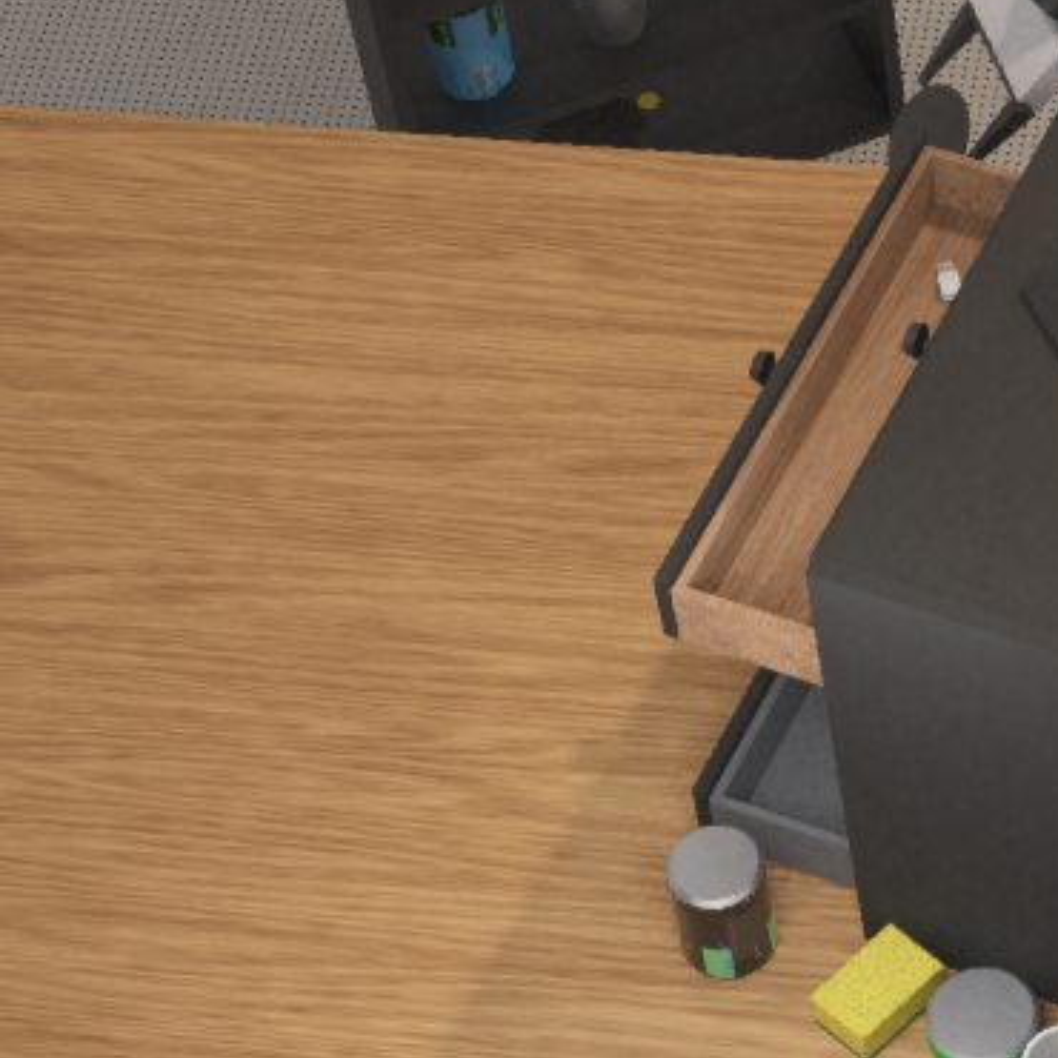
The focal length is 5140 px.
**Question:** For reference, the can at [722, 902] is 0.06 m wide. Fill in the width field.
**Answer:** 0.06 m

